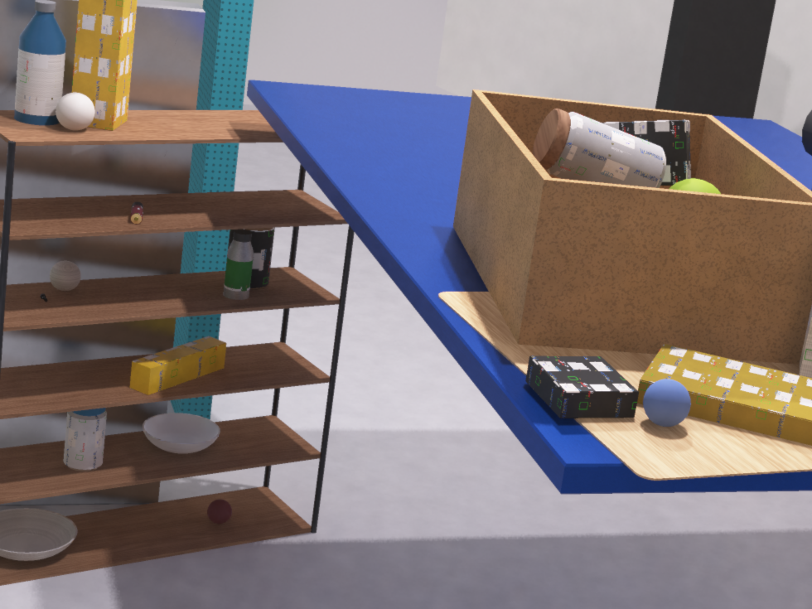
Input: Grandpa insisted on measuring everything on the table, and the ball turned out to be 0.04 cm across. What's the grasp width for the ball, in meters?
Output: Roughly 0.04 m. The 0.04 cm figure must have the wrong number or unit.
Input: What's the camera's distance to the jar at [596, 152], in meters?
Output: 1.79 m
